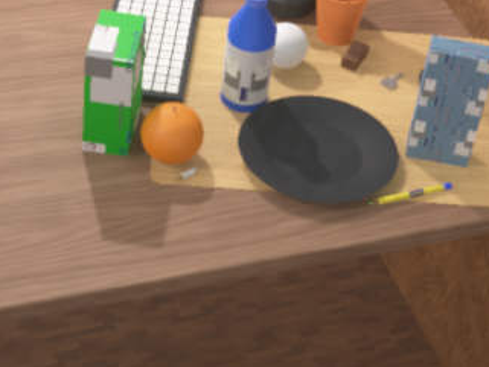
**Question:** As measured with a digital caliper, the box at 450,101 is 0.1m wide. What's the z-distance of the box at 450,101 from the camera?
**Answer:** 2m

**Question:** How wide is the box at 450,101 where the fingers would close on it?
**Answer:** 0.1m

